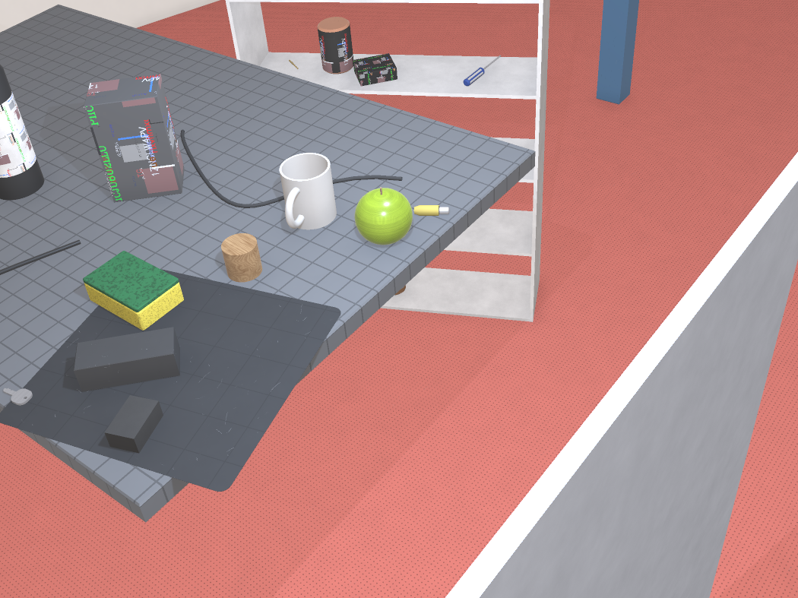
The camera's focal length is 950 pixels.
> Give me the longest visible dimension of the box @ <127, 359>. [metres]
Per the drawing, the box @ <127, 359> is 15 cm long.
0.15 m
